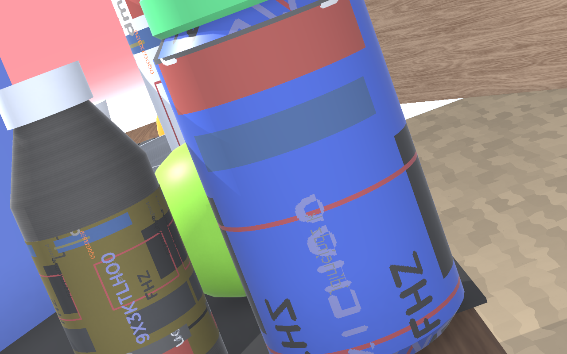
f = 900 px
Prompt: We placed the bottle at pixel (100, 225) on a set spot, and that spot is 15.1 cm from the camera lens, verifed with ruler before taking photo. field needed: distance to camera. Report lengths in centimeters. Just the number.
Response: 15.1

